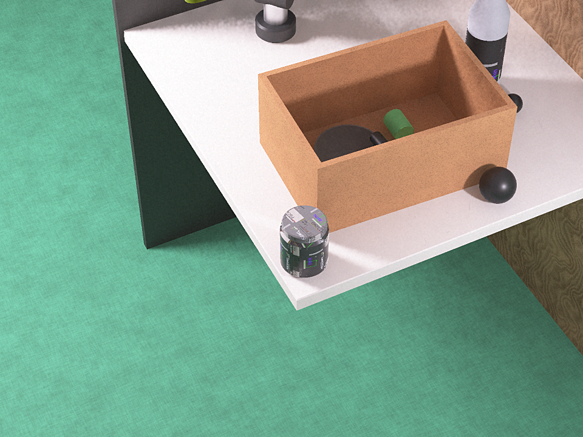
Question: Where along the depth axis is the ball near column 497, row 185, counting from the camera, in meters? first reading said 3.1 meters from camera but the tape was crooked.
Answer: That's 2.24 meters.

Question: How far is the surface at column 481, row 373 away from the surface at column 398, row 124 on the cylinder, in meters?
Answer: Estimated: 0.76 meters.

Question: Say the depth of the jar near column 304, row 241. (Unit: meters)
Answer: Around 2.1 meters.

